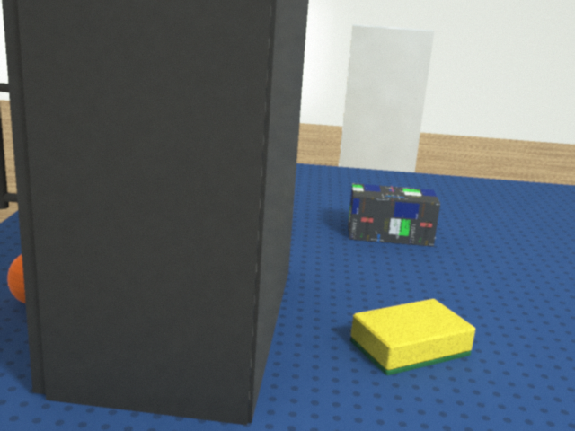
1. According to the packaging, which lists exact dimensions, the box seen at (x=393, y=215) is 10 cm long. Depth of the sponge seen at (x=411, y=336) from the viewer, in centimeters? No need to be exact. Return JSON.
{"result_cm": 50}
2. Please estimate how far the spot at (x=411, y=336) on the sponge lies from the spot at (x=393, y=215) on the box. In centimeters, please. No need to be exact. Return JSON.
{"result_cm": 26}
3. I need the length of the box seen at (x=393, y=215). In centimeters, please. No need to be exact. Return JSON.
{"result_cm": 10}
